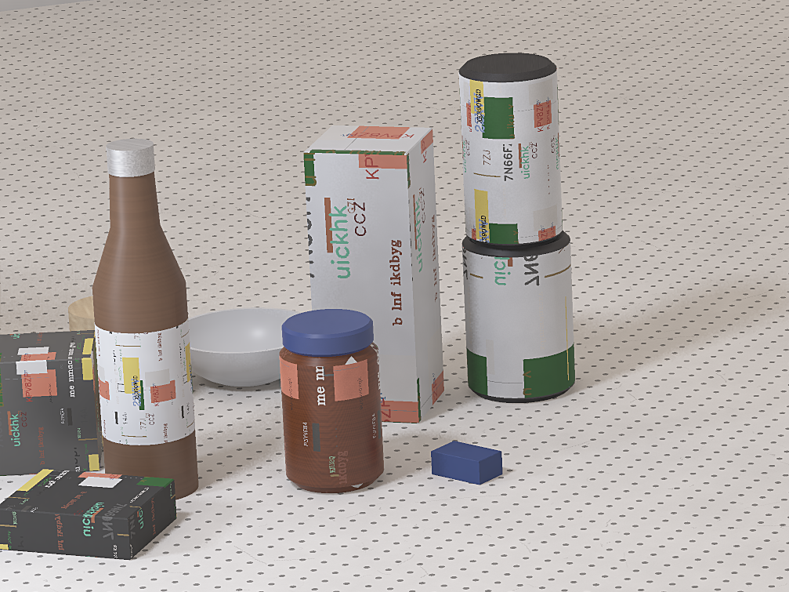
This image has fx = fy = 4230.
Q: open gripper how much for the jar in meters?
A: For the jar, the width is 0.06 m.
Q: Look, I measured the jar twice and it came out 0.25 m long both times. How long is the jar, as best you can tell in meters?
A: The overall length of the jar works out to 0.25 m.
